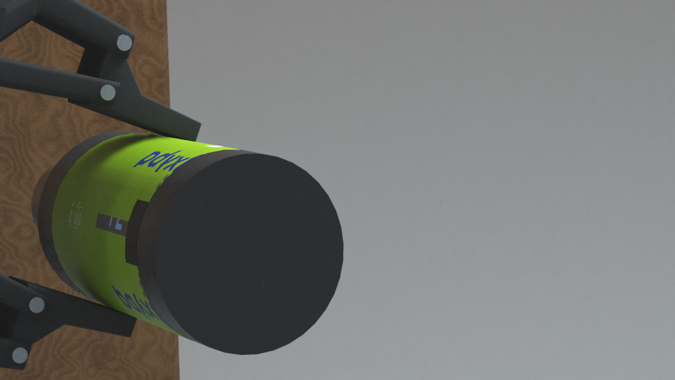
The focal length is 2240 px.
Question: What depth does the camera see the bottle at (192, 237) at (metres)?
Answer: approx. 0.585m

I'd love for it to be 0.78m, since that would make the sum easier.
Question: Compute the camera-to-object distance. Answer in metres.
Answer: approx. 0.585m

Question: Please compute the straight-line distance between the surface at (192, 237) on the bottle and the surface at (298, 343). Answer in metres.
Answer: approx. 1.659m

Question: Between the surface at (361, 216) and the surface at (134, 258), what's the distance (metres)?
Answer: approx. 1.838m

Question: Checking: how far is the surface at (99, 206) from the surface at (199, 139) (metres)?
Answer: approx. 1.937m

